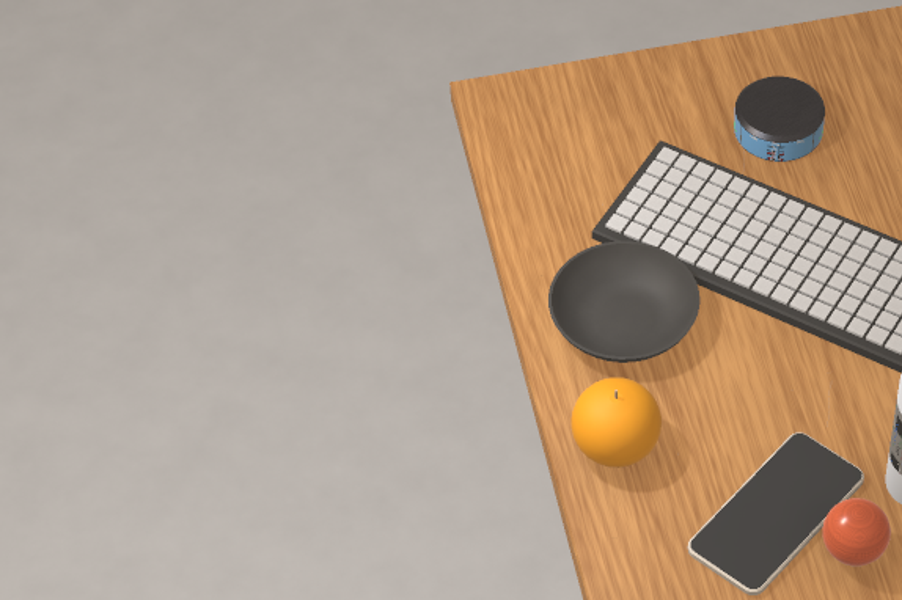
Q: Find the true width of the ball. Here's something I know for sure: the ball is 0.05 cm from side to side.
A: It looks closer to 0.05 meters, so I'd double-check that 0.05 cm.
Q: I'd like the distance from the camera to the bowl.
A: 2.25 meters
